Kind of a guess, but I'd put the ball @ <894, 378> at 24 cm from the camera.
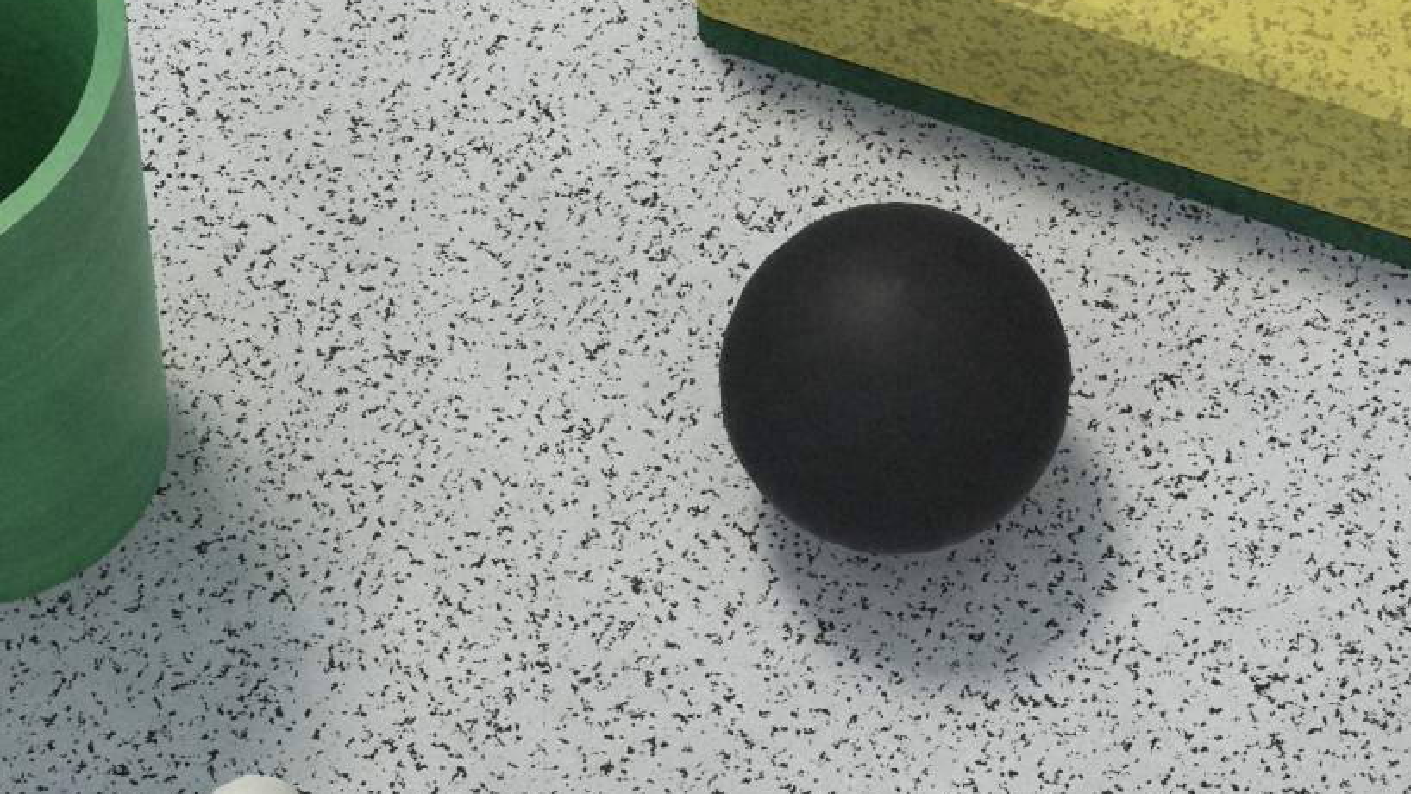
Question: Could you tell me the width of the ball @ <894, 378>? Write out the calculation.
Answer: Distance: about 42.6 cm
Endpoints: (722, 393), (1071, 363)
Span in the image = sqrt((1071 - 722)^2 + (393 - 363)^2) = 350 px
Focal length: about 3580 px
Physical span = distance * span in the image / focal length = 42.6 * 350 / 3580 = 4.2 cm
